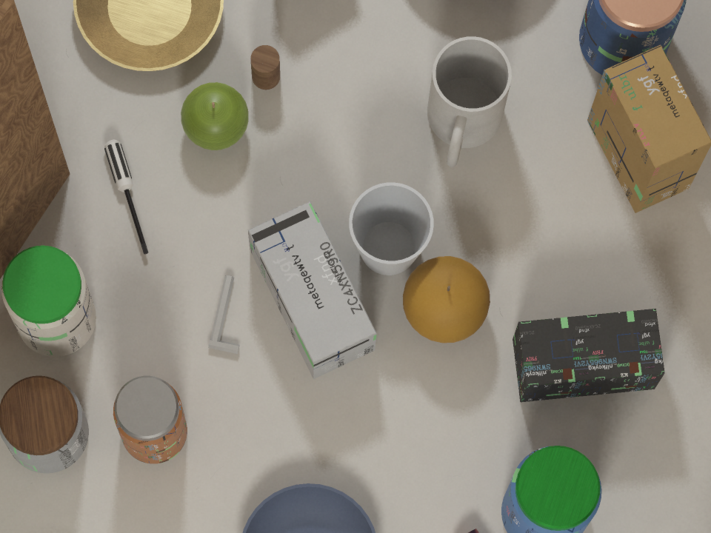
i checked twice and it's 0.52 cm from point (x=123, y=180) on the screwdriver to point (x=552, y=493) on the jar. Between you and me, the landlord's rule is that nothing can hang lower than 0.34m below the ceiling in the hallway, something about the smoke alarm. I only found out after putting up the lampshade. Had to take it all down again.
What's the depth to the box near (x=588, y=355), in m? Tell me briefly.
The camera is 2.34m from the box near (x=588, y=355).
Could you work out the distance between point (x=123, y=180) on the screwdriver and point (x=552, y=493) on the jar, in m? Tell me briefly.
It looks closer to 0.52m, so I'd double-check that 0.52 cm.
